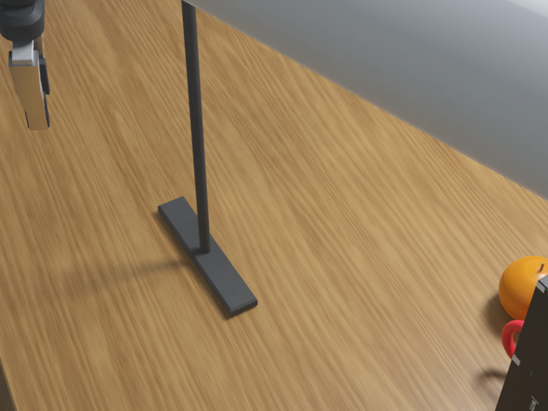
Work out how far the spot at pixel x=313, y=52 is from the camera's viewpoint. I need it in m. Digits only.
0.404
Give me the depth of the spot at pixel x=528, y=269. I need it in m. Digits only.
0.903
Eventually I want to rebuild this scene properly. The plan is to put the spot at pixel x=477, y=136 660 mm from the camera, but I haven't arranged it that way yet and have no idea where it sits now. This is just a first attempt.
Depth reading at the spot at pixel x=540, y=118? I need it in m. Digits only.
0.328
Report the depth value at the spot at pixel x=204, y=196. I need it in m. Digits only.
0.916
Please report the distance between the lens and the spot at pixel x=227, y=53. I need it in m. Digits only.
1.213
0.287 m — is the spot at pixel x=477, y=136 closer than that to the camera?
no
